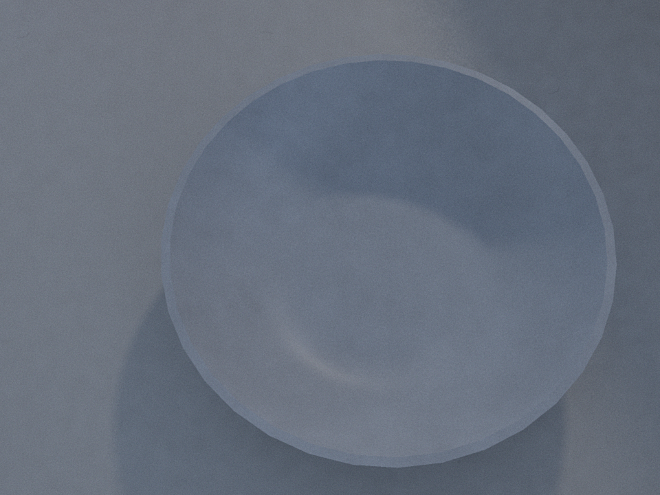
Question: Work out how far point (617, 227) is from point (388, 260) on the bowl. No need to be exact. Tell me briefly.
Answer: Looks like 0.09m.

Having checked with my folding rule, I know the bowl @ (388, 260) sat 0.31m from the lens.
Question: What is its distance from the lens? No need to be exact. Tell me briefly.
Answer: 0.31m, going by the figure you gave.

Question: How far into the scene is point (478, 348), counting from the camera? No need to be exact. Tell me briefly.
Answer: The camera is 0.29m from point (478, 348).

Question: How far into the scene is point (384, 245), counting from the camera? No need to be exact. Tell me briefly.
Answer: Depth: 0.31m.

